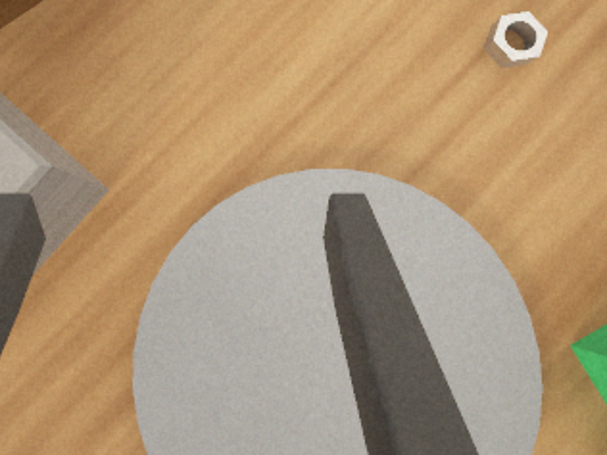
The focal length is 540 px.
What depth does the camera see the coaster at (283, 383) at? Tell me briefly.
The coaster at (283, 383) has a depth from the camera of 0.143 meters.
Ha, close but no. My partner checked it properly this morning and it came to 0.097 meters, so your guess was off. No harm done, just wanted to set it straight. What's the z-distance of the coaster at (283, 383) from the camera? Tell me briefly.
The distance between the lens and the coaster at (283, 383) is 0.097 meters.
